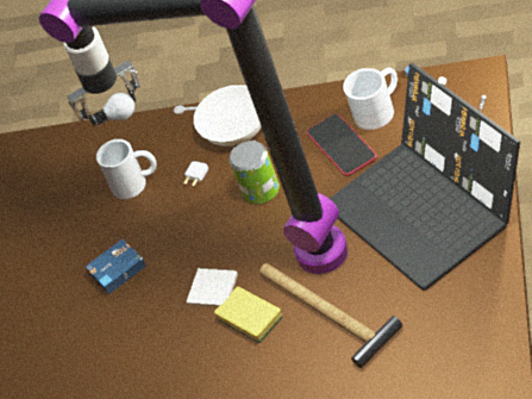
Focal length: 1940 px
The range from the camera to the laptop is 3.66 m.
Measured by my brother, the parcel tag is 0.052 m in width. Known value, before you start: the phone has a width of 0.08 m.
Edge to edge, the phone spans 0.08 m.
